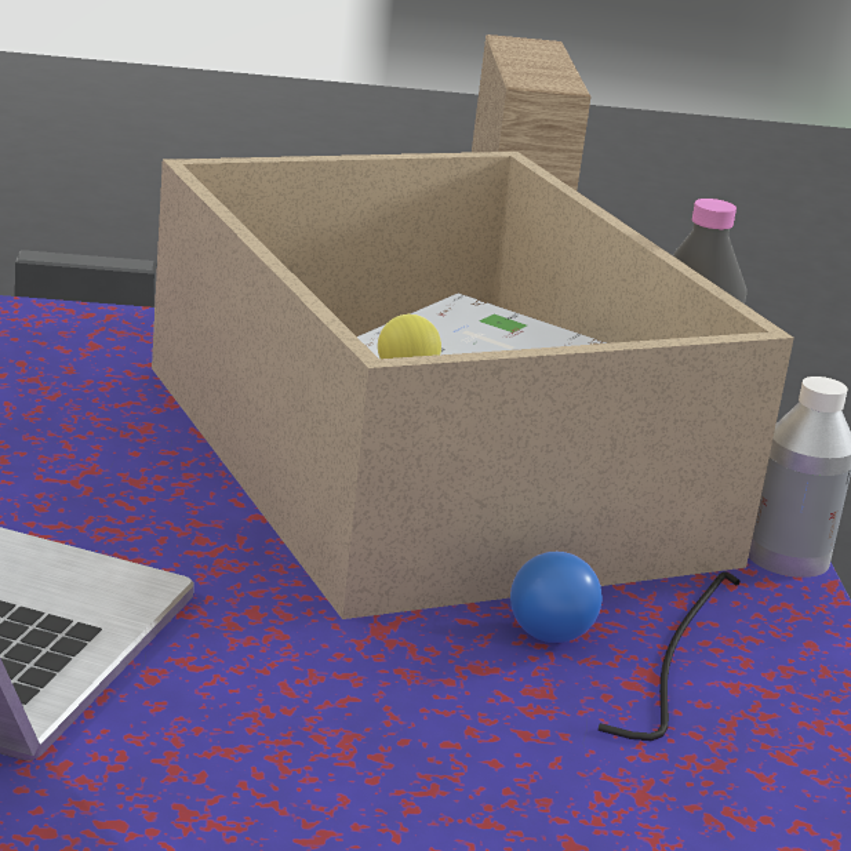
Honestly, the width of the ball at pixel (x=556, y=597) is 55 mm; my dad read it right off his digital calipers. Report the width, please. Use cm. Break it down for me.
Real size = 5.5 cm (given)
No estimate is needed, so the answer is 5.5 cm.
